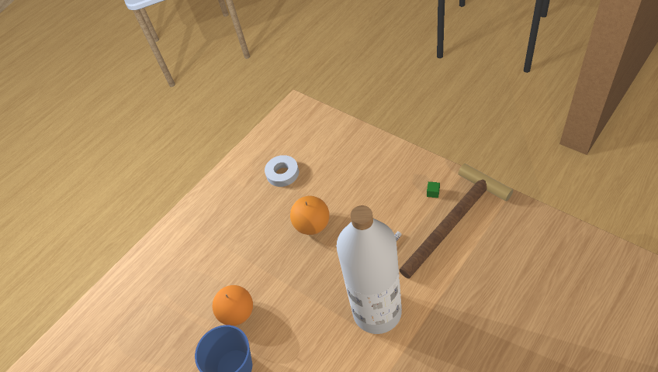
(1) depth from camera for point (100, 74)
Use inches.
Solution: 111 in from the camera.
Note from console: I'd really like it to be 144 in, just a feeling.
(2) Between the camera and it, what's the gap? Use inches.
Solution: Maybe 111 in.
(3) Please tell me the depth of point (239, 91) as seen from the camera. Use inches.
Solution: The depth is 102.7 in.
